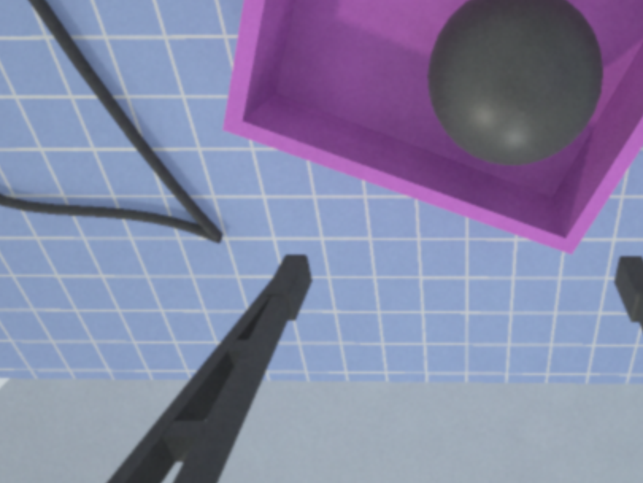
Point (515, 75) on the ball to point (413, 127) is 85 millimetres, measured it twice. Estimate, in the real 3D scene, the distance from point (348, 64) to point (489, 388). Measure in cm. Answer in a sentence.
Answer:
It comes to 56.1cm.
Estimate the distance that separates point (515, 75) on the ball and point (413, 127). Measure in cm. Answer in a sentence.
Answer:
It's 8.5cm, as stated.
